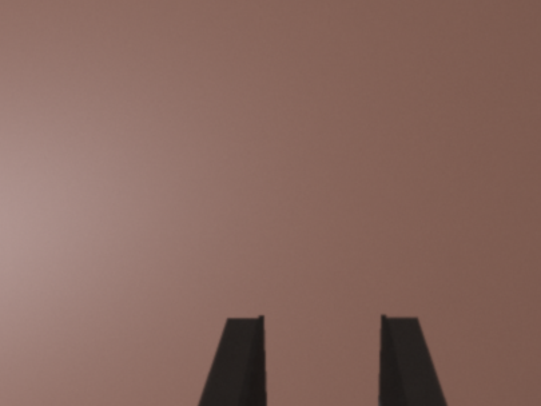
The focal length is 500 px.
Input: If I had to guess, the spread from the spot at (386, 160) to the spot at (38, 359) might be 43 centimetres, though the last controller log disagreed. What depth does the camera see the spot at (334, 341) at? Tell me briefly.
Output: 16.1 centimetres from the camera.
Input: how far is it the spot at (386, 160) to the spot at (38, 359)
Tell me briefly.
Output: roughly 15 centimetres
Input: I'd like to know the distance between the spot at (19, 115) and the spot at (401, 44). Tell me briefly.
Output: Roughly 13.6 centimetres in a straight line.
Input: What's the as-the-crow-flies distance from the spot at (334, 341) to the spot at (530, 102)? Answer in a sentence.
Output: That's roughly 9.3 centimetres.
